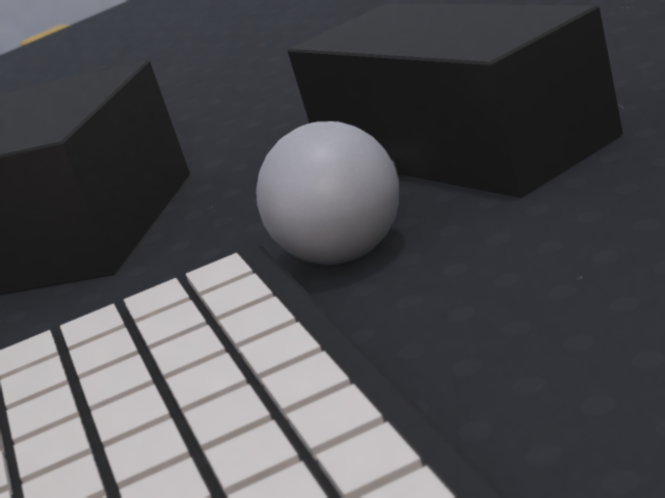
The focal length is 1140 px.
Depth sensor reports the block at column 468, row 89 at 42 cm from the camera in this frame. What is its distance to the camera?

It's 42 cm.

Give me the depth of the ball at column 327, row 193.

The depth is 38.7 cm.

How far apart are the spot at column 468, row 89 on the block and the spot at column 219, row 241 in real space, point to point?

It comes to 12.3 cm.

